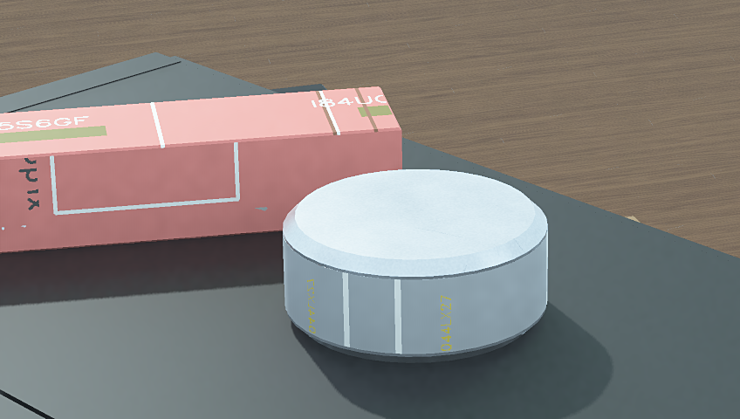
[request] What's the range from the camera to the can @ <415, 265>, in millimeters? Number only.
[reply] 803
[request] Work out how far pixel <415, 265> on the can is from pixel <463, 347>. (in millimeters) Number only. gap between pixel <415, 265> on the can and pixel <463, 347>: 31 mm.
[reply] 31
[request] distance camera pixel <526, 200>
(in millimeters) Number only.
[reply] 836
